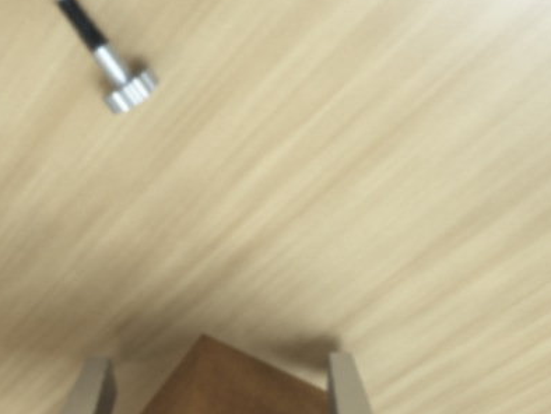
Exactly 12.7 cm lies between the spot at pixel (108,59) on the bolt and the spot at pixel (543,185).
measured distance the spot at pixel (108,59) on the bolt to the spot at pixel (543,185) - 12.7 cm.
